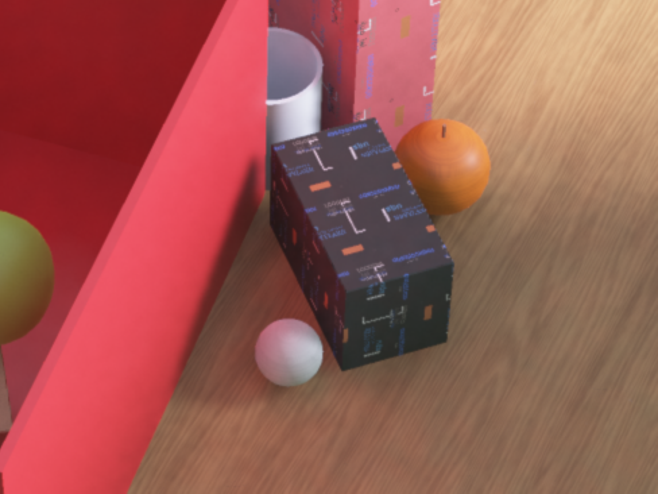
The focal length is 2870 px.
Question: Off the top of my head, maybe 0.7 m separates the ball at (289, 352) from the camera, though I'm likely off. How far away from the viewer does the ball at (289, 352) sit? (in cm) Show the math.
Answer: Actual span ≈ 3.9 cm
Edge pixels: (255, 352), (321, 352)
Apparent span = 321 − 255 = 66 px
Depth = focal length × actual span ÷ apparent span = 2870 × 3.9 ÷ 66 = 169.6 cm
